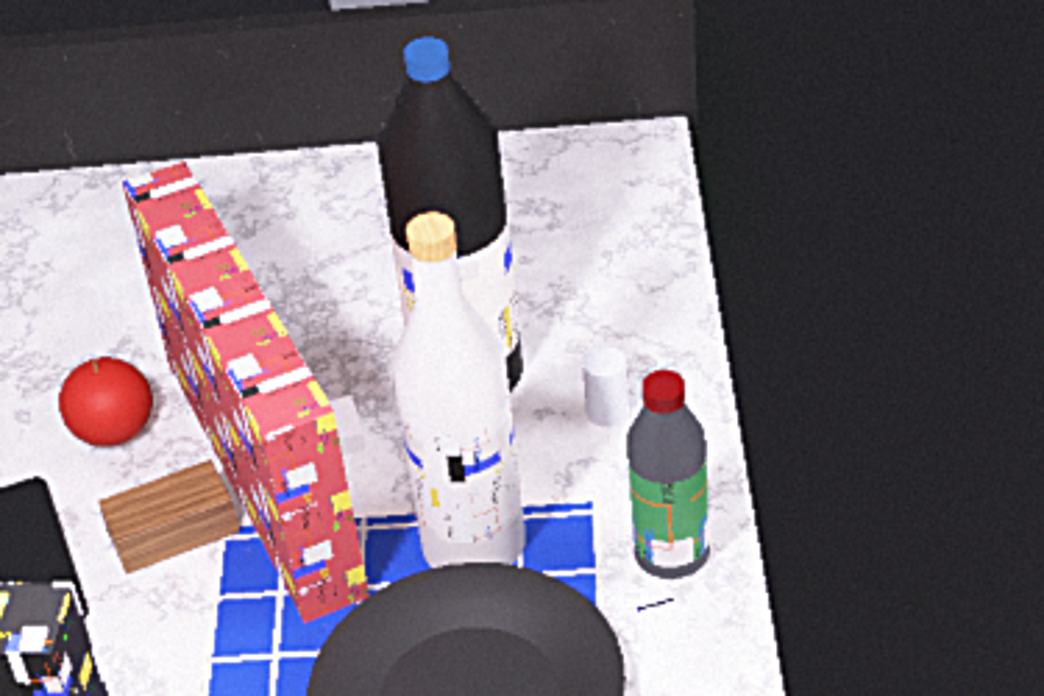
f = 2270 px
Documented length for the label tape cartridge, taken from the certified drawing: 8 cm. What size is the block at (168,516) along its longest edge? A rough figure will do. About 9 cm
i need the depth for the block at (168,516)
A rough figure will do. About 164 cm
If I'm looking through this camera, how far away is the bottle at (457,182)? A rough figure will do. About 161 cm
